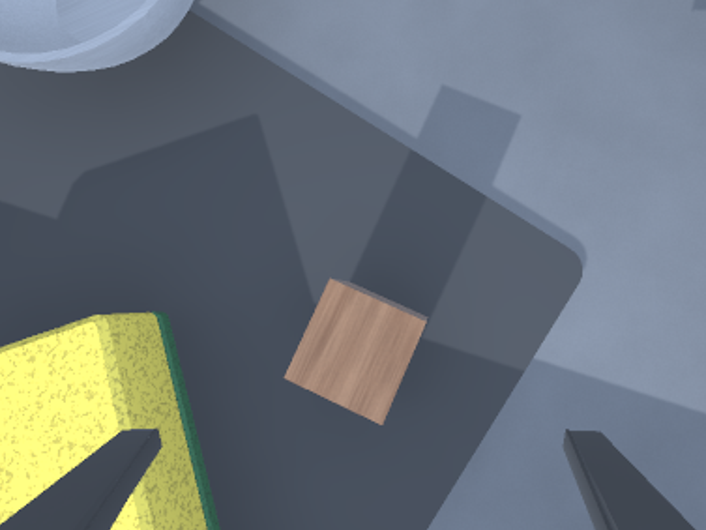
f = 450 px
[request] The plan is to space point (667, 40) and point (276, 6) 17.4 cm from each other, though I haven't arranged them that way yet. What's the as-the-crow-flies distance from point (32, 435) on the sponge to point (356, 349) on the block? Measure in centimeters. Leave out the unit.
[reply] 9.3
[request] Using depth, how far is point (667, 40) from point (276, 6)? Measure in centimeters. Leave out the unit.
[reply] 15.3
